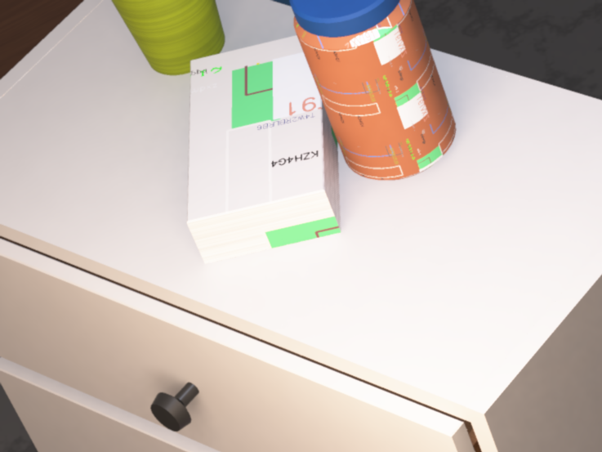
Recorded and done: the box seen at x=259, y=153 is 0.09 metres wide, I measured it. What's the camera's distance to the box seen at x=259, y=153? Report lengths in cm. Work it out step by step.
Physical size ≈ 9.0 cm (your figure)
Edges: (187, 164), (332, 130)
Size in pixels = √((332 − 187)² + (164 − 130)²) = 149 px
Focal length ≈ 2730 px
Distance = focal length × physical size / size in pixels = 2730 × 9.0 / 149 = 164.9 cm
